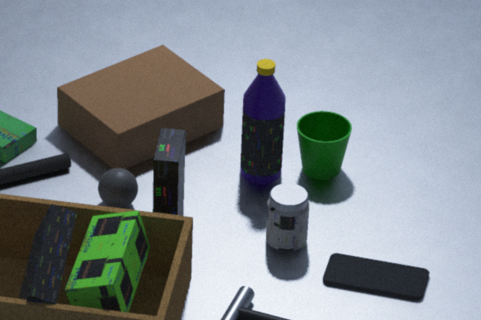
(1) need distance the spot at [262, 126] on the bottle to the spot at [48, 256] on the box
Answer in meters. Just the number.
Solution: 0.52
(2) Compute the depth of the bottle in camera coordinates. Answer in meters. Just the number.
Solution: 3.9
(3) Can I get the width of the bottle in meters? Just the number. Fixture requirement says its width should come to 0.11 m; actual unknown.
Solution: 0.07
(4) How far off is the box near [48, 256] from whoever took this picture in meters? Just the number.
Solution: 3.57
